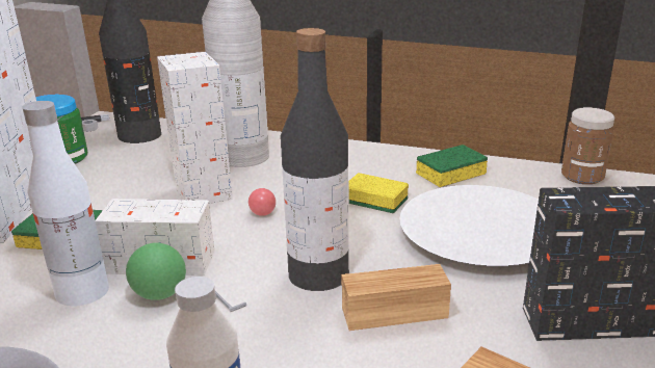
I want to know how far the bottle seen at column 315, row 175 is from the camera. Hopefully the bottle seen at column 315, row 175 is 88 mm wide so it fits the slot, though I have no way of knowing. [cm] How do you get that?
Physical span ≈ 7.3 cm
Edge pixels: (282, 159), (347, 159)
Span in the image = 347 − 282 = 65 px
Focal length ≈ 690 px
Depth = focal length × physical span ÷ span in the image = 690 × 7.3 ÷ 65 = 77.5 cm
